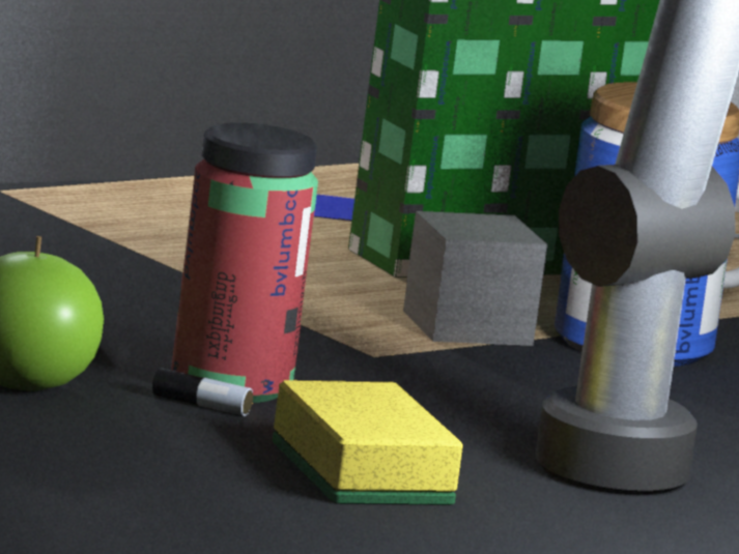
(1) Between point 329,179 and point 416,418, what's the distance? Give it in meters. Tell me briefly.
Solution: Close to 0.6 metres.
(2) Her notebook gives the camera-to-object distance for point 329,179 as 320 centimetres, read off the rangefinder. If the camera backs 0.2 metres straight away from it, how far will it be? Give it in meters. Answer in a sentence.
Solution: That comes to 3.4 metres.
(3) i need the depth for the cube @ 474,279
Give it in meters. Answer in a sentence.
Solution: The camera is 2.84 metres from the cube @ 474,279.
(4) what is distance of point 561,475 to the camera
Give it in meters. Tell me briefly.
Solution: Depth: 2.61 metres.
